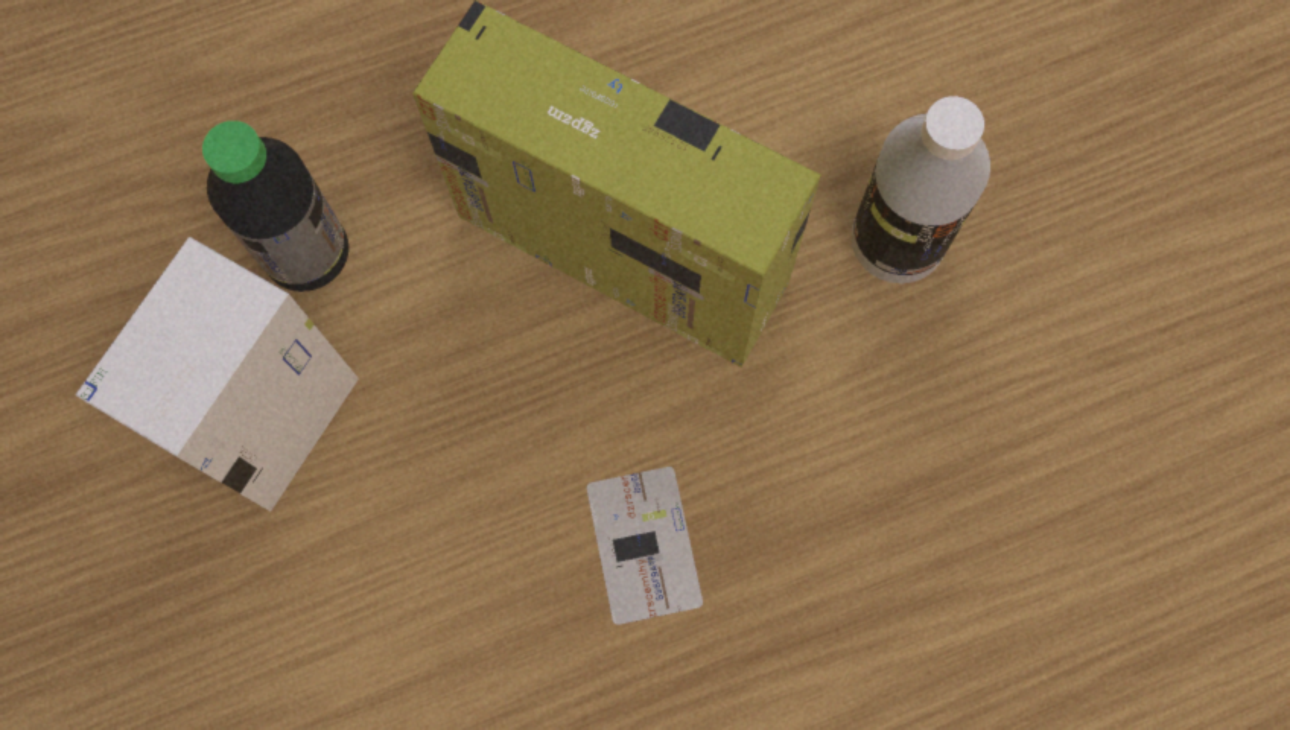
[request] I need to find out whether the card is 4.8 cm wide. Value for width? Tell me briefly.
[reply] My estimate is 5.3 cm.
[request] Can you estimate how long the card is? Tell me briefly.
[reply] Looks like 8.5 cm.
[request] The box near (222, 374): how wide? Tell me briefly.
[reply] Looks like 9.5 cm.
